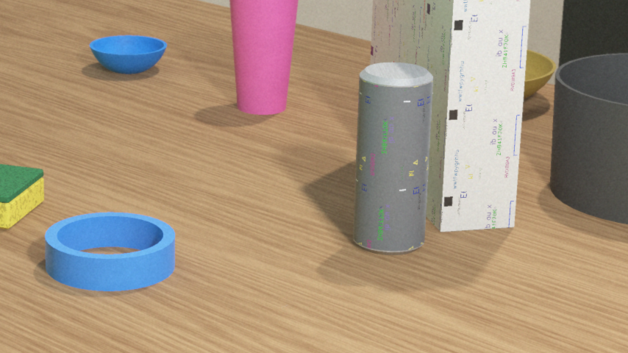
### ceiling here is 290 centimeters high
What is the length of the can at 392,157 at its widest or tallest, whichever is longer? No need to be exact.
~14 centimeters.

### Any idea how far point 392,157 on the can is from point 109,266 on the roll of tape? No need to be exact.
~22 centimeters.

